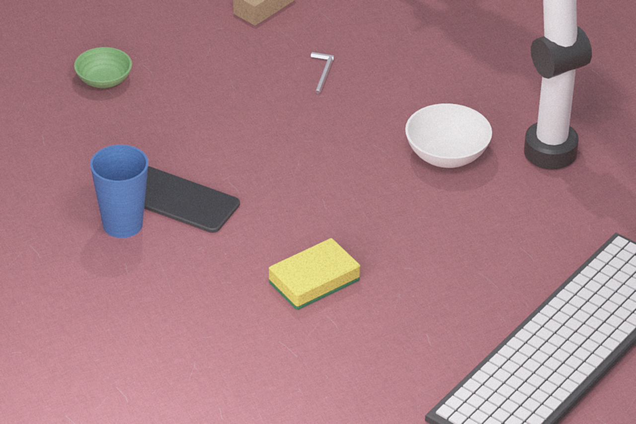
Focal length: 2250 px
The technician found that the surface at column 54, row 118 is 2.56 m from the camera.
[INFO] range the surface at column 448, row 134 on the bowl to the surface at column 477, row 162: 0.05 m.
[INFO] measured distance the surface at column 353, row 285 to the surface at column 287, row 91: 0.33 m.
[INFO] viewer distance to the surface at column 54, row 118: 2.56 m.
